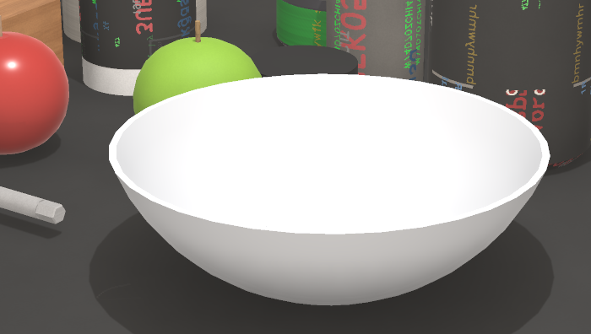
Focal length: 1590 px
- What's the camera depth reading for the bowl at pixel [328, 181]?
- It's 0.714 m away.
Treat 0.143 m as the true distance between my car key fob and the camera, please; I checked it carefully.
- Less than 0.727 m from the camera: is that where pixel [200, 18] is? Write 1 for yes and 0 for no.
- 0
